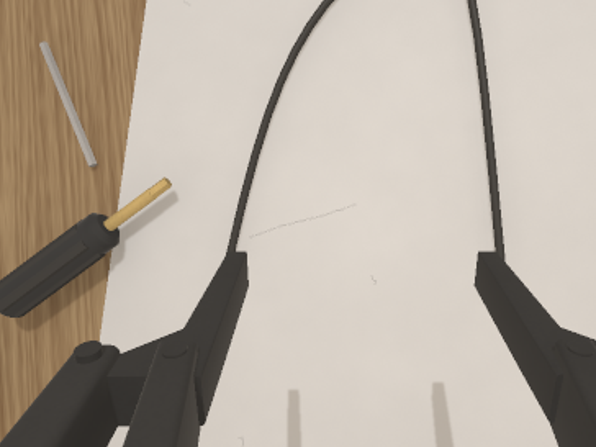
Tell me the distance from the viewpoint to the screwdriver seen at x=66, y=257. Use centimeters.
Around 25.1 centimeters.
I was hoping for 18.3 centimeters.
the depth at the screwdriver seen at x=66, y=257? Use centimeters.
Around 25.1 centimeters.
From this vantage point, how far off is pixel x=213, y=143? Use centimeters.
Around 25.9 centimeters.
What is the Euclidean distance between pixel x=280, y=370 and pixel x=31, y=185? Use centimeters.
Around 17 centimeters.
